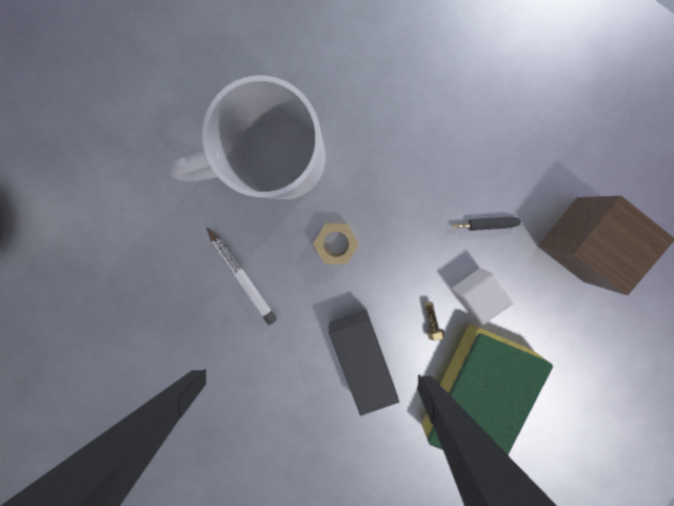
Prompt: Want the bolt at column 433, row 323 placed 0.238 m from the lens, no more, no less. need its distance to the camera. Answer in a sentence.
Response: The z-distance from the camera to the bolt at column 433, row 323 is 0.33 m.

